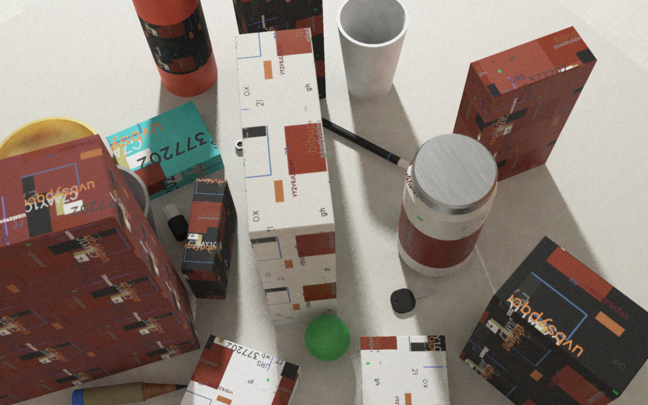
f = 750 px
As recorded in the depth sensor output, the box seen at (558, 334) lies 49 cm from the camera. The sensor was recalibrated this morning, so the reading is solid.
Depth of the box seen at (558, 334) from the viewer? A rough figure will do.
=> 49 cm
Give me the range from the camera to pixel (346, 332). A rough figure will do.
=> 63 cm
